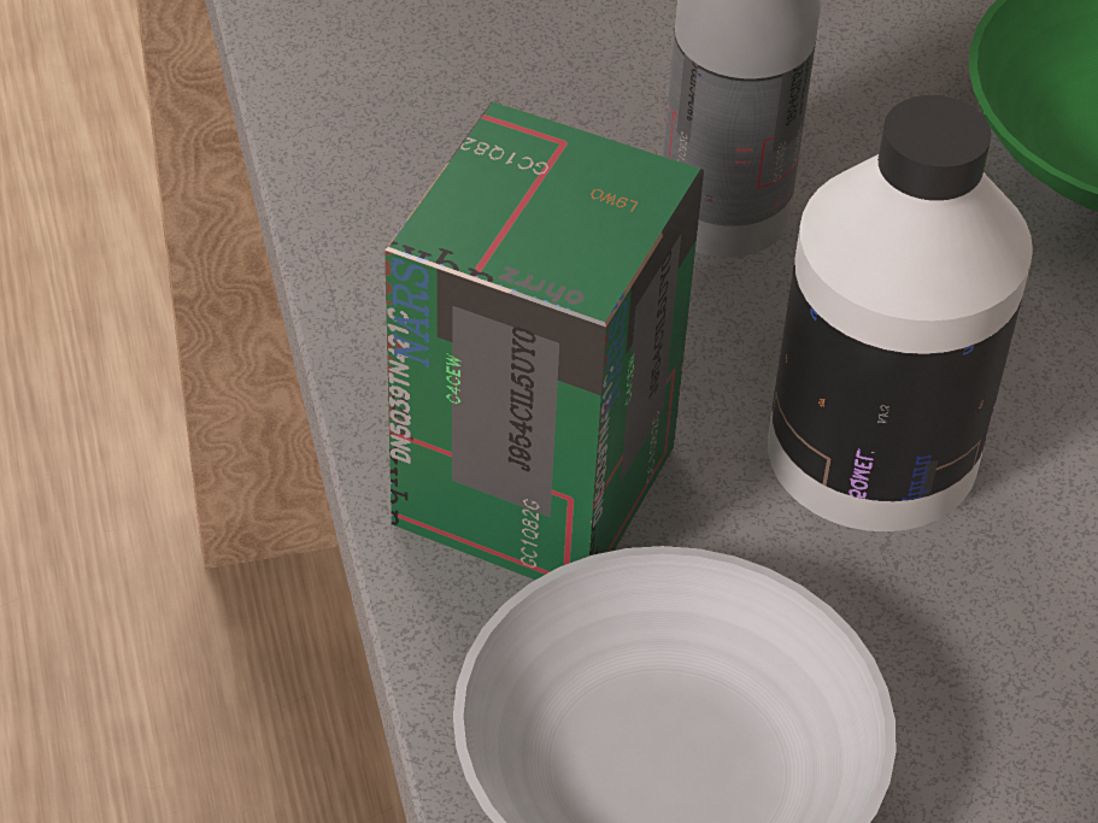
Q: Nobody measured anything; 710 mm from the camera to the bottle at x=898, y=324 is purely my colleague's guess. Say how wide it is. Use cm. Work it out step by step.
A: Depth ≈ 74.7 cm
Edges: (791, 285), (1011, 340)
Apparent size = √((1011 − 791)² + (340 − 285)²) = 227 px
Focal length ≈ 2520 px
Actual size = depth × apparent size / focal length = 74.7 × 227 / 2520 = 6.7 cm
